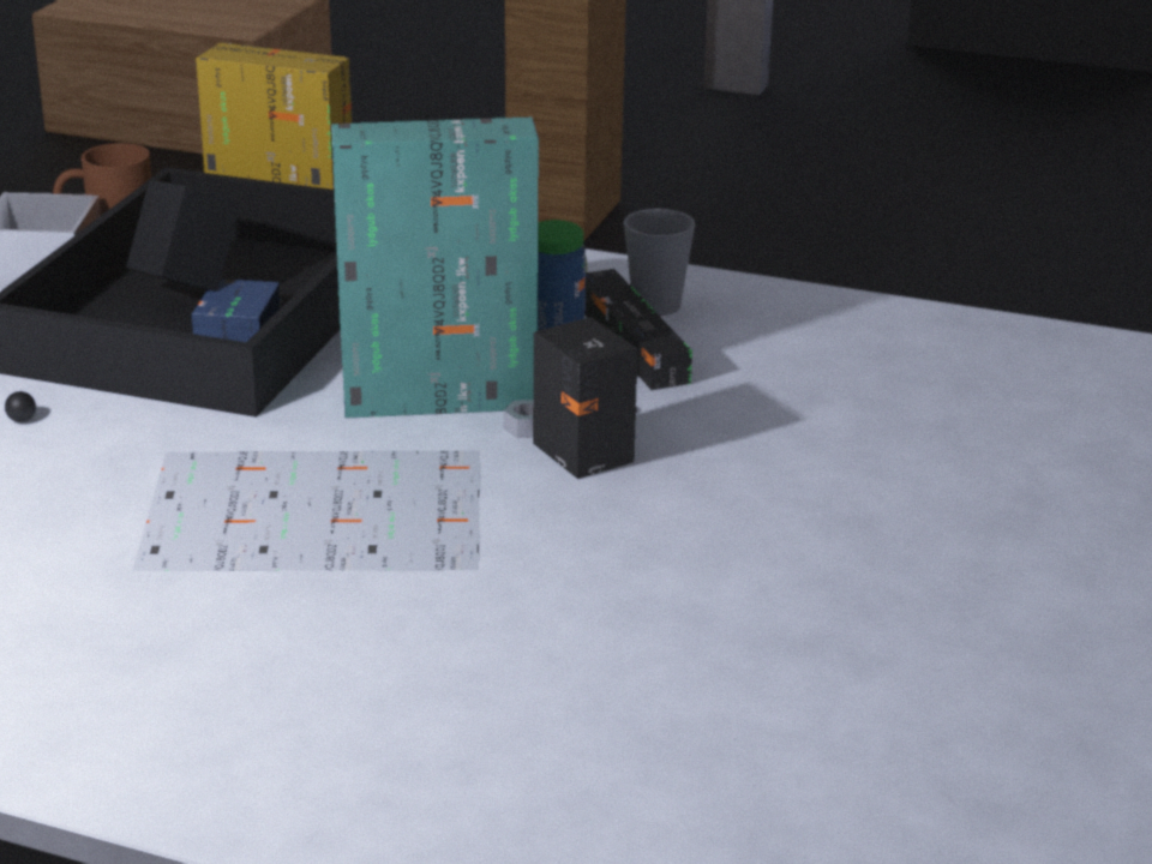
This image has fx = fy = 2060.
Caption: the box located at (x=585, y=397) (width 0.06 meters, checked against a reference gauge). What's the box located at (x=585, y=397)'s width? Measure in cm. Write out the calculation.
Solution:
Real span = 6.0 cm, as given
Answer: 6.0 cm
